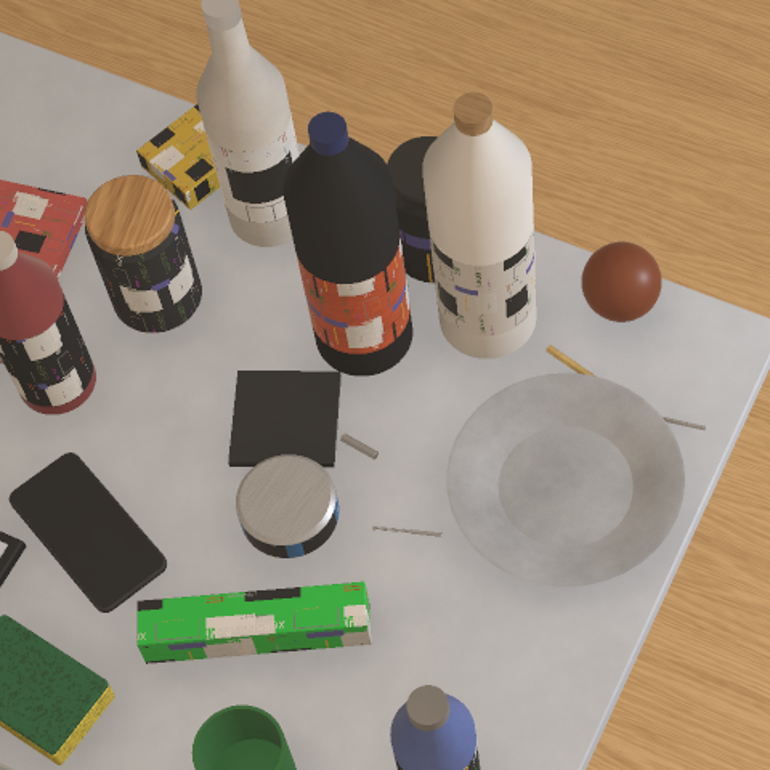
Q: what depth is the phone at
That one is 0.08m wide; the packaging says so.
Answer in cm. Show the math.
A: True span = 8.0 cm (given)
Opposite edges: (55, 558), (119, 505)
Span in pixels = √((119 − 55)² + (558 − 505)²) = 83 px
Focal length ≈ 2000 px
Distance from the camera = focal length × true span / span in pixels = 2000 × 8.0 / 83 = 192.8 cm
